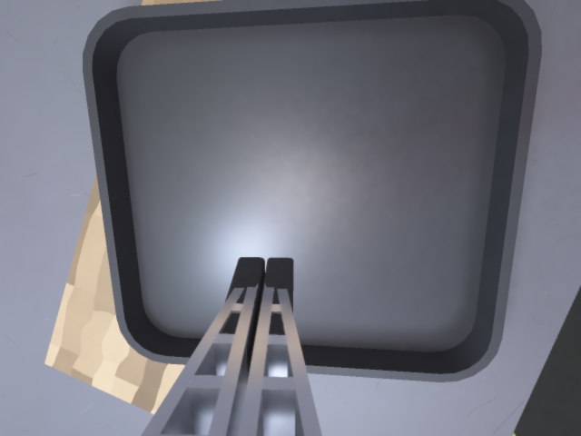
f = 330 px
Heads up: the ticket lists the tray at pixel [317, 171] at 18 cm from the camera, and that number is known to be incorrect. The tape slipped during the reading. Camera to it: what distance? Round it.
I'd estimate 25 cm.
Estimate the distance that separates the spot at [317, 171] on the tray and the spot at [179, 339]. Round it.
I get 19 cm.
